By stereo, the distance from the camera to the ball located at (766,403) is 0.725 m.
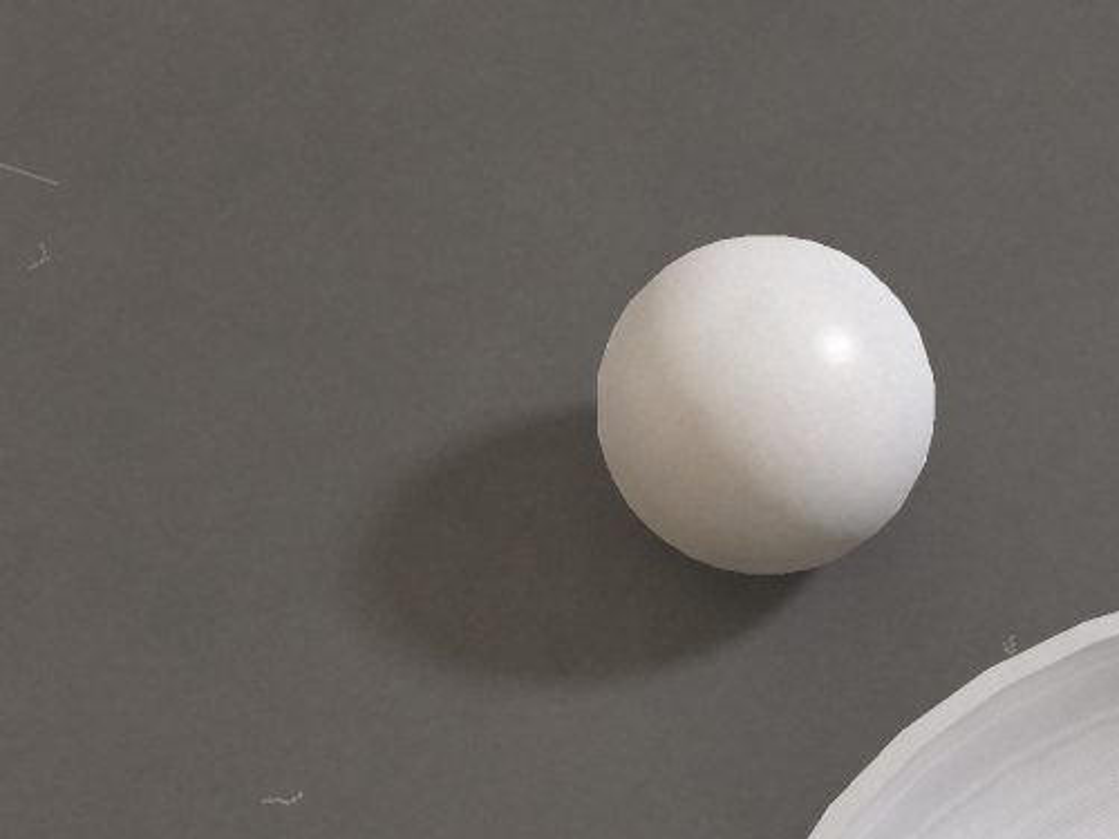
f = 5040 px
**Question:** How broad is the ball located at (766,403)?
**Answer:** 0.05 m

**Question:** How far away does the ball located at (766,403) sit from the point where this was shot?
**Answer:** That's 0.725 m.

